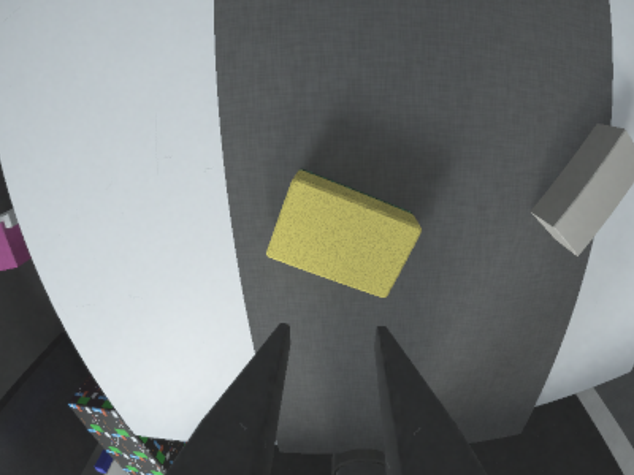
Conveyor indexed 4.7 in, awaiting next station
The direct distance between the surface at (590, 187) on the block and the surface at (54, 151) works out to 20.7 in.
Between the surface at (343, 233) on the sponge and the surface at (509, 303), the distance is 8.1 in.
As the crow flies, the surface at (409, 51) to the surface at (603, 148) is 7.6 in.
